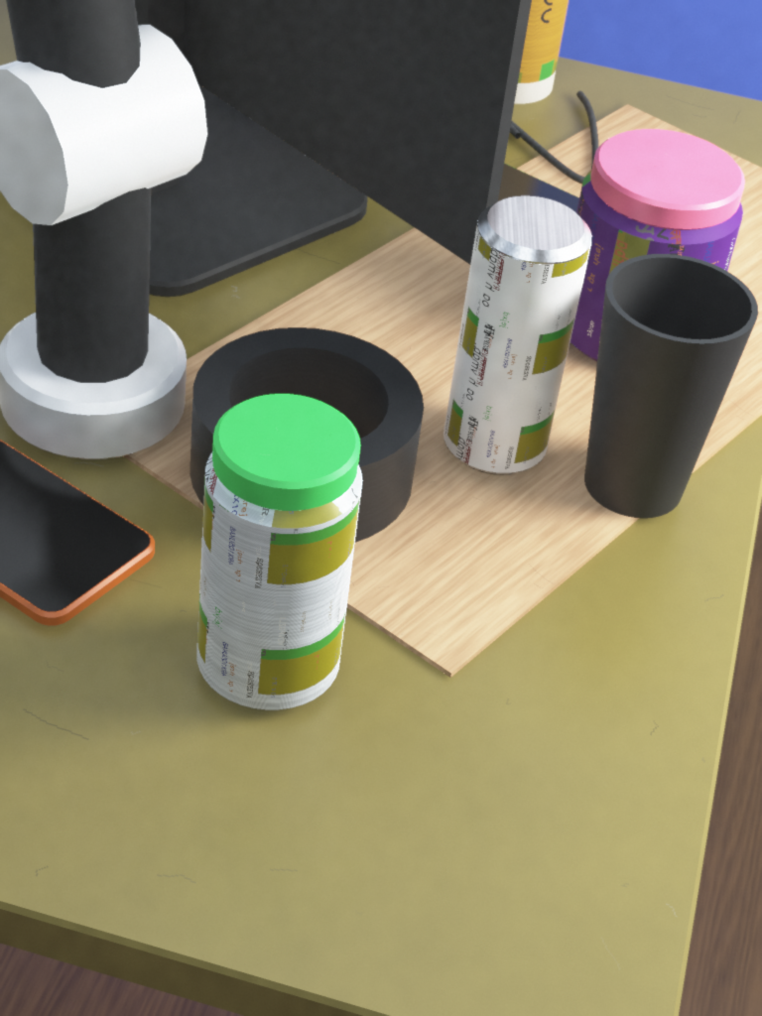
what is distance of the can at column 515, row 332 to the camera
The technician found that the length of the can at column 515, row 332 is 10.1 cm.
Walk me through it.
Actual size = 10.1 cm, as given
Edges: (494, 473), (540, 197)
Size in the image = sqrt((540 - 494)^2 + (473 - 197)^2) = 280 px
Focal length: about 1770 px
Depth = focal length * actual size / size in the image = 1770 * 10.1 / 280 = 63.8 cm
